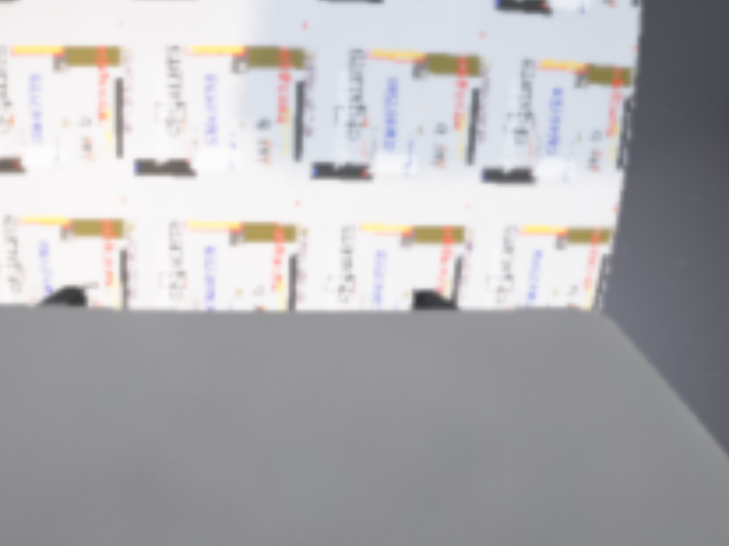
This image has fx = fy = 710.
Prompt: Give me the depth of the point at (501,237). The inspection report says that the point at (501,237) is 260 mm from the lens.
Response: 260 mm.

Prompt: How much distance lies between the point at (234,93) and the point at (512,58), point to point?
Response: 97 mm.

